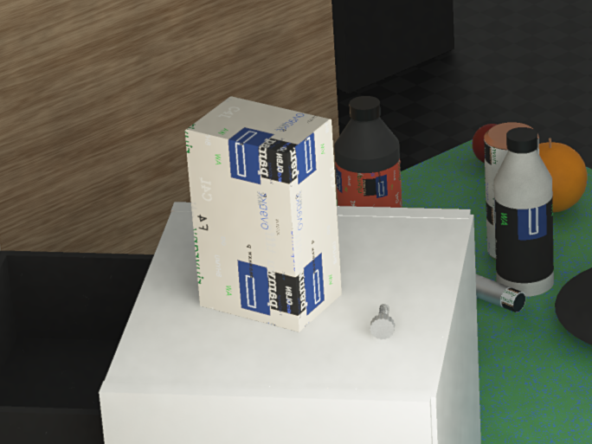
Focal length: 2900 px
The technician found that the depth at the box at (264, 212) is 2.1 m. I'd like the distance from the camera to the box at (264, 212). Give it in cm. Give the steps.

Distance = 210.0 cm (given)
So the depth is 210.0 cm.
